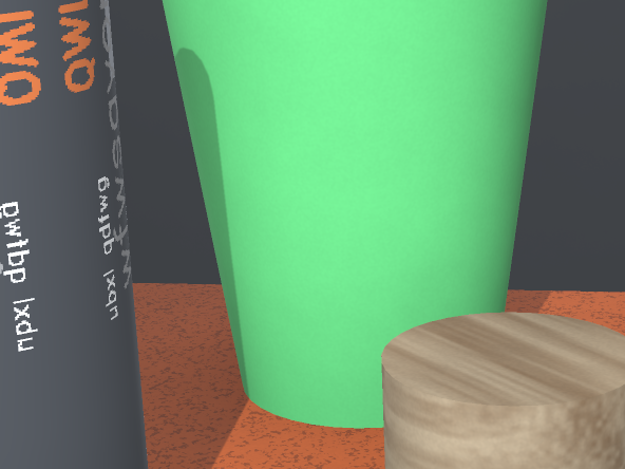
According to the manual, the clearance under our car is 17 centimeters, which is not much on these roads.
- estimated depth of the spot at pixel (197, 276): 74.8 centimeters
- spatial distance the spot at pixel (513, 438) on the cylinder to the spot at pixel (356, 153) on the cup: 7.3 centimeters
